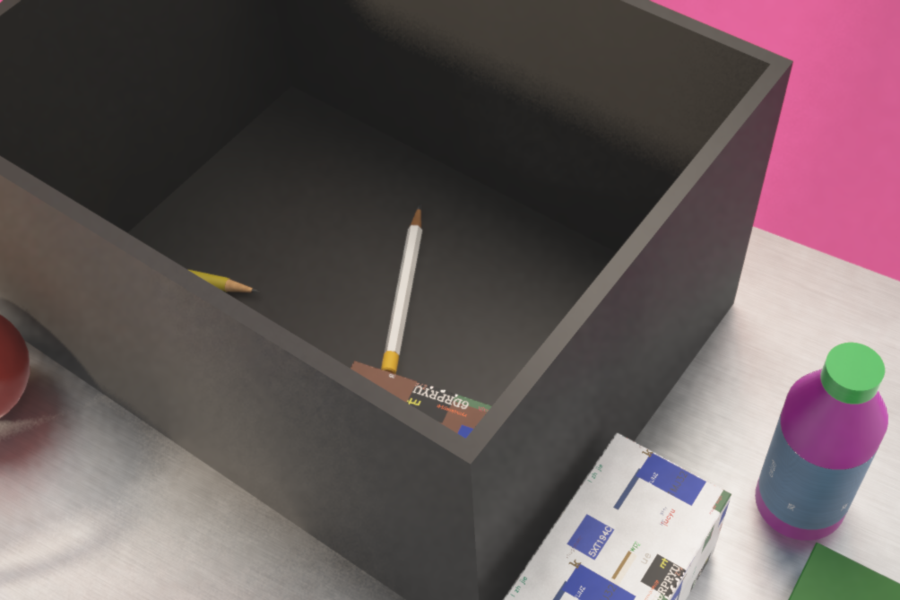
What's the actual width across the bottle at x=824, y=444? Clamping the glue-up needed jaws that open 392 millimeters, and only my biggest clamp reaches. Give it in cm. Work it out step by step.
Depth ≈ 66.2 cm
Edge pixels: (779, 418), (871, 462)
Apparent size = √((871 - 779)² + (462 - 418)²) = 102 px
Focal length ≈ 1220 px
Physical size = depth · apparent size / focal length = 66.2 · 102 / 1220 = 5.5 cm
